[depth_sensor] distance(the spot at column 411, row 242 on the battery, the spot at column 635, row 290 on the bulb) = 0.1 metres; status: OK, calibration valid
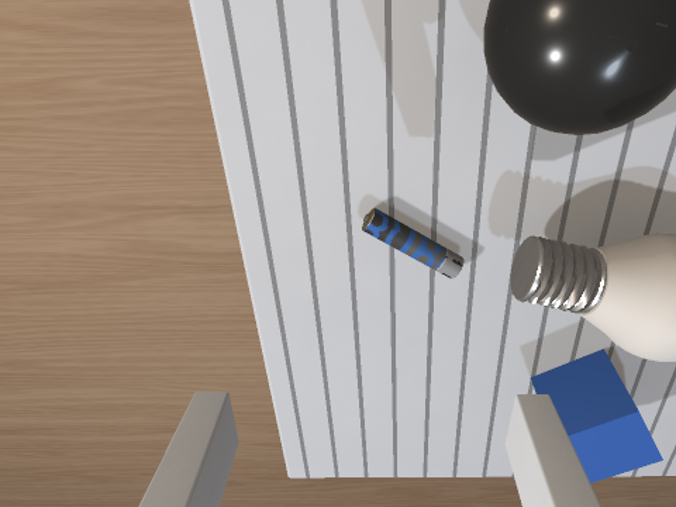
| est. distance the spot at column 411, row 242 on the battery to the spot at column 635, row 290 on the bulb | 0.1 metres. |
